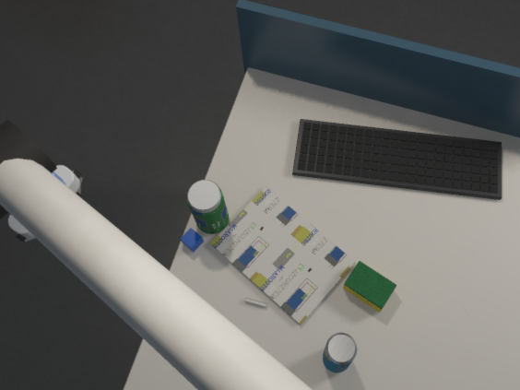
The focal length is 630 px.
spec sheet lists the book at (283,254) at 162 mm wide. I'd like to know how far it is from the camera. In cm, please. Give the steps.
Real size = 16.2 cm (given)
Endpoints: (255, 283), (310, 223)
Size in the image = √((310 - 255)² + (283 - 223)²) = 81 px
Depth = focal length · real size / size in the image = 630 · 16.2 / 81 = 126.0 cm
